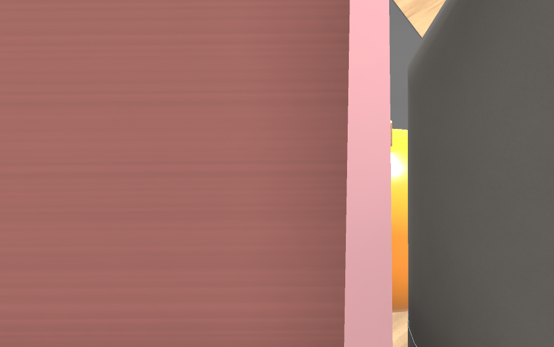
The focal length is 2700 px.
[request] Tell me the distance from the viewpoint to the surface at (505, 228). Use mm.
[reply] Its depth is about 687 millimetres.
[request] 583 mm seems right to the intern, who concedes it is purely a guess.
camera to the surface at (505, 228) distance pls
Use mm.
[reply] It's 687 millimetres away.
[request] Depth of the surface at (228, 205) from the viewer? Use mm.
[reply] Its depth is about 938 millimetres.
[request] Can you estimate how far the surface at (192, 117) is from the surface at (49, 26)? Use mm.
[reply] I'd say 58 millimetres.
